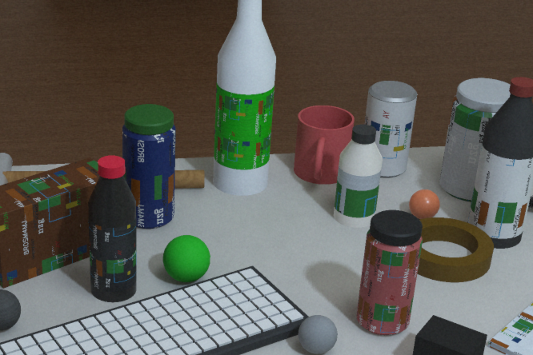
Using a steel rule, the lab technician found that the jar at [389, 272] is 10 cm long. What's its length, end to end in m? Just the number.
0.1
